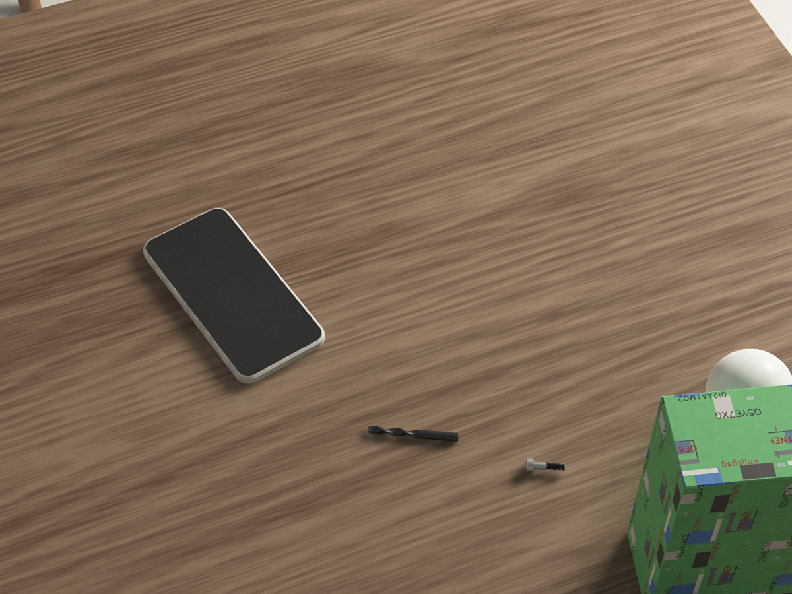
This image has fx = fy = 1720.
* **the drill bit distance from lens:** 112.8 cm.
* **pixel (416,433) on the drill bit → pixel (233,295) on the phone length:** 16.6 cm.
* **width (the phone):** 7 cm.
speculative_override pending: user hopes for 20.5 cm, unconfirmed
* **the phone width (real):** 7 cm.
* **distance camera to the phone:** 118.8 cm.
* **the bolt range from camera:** 111.1 cm.
